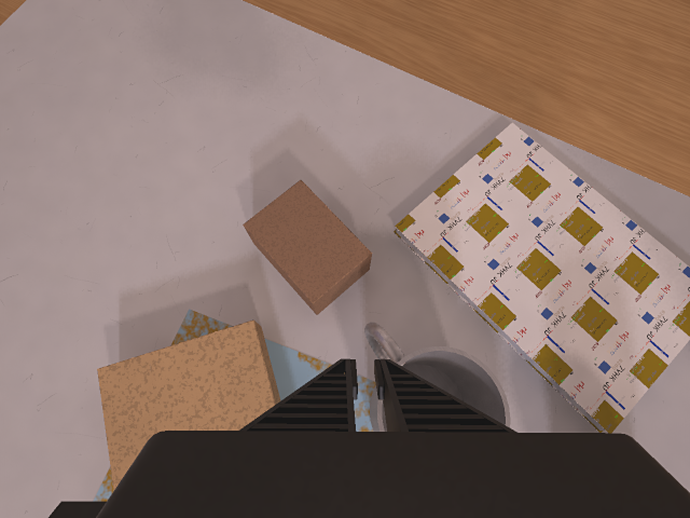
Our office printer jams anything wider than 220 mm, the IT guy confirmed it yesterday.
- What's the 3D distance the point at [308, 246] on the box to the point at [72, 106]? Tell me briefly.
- It comes to 322 mm.
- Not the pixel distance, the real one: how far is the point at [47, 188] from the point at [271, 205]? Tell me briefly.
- Just about 244 mm.
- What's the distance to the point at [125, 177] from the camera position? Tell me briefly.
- Roughly 444 mm from the viewpoint.
